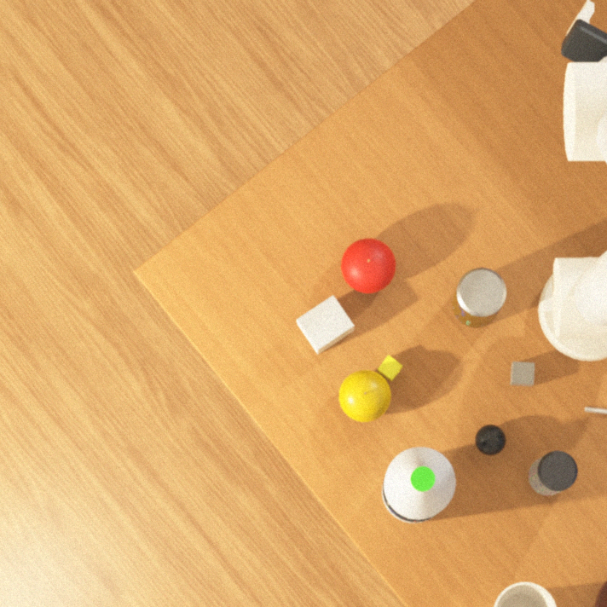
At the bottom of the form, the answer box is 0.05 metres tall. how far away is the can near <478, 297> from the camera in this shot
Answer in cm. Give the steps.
True span ≈ 6.3 cm
Edges: (457, 287), (500, 308)
Span in the image = sqrt((500 - 457)^2 + (308 - 287)^2) = 48 px
Focal length ≈ 1890 px
Depth = focal length * true span / span in the image = 1890 * 6.3 / 48 = 248.1 cm
